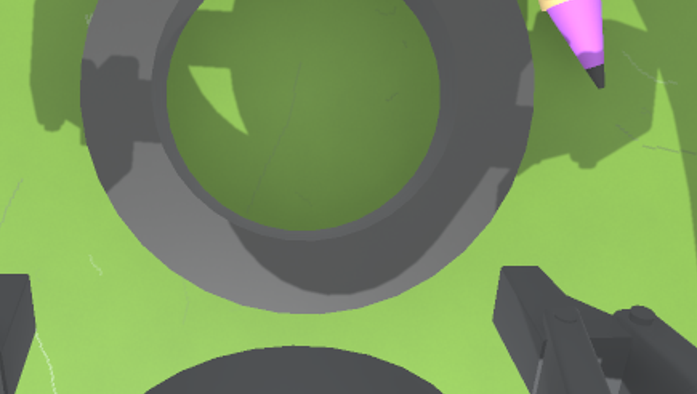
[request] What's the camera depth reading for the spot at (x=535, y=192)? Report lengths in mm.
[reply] 225 millimetres
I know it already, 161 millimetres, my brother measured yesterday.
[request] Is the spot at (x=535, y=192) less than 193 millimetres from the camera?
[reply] Yep
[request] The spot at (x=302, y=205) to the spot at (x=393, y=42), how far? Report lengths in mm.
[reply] 37 millimetres
